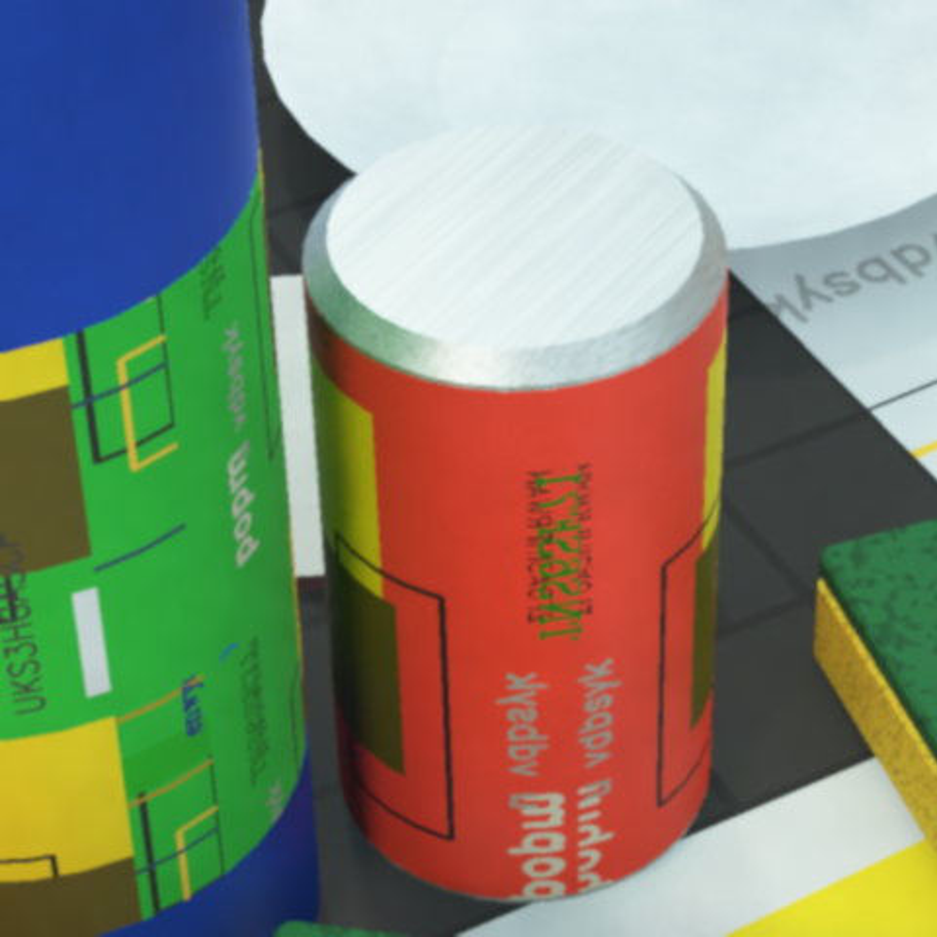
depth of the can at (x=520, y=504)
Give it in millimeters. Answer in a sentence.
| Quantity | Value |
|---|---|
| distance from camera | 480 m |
I think there's been a mix-up: it looks like 482 millimetres, not 480 m.

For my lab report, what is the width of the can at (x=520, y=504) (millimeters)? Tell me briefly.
Approximately 64 millimetres.

